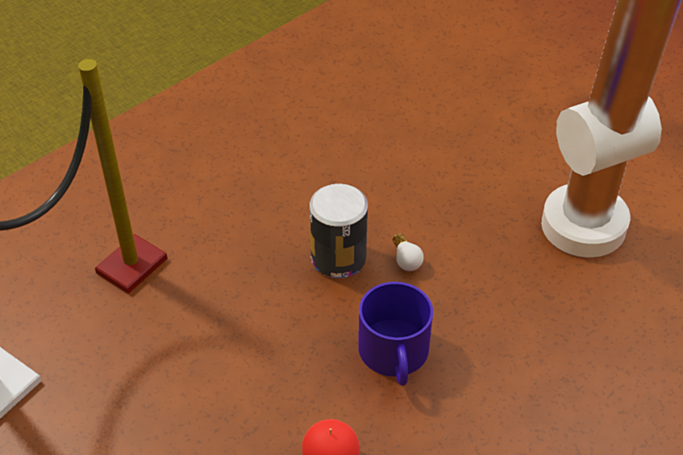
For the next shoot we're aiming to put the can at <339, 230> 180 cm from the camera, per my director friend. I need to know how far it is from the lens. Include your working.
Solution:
Actual size ≈ 12.3 cm
Edge pixels: (338, 184), (338, 277)
Size in pixels = 277 - 184 = 93 px
Focal length ≈ 1090 px
Distance = focal length · actual size / size in pixels = 1090 · 12.3 / 93 = 144.2 cm
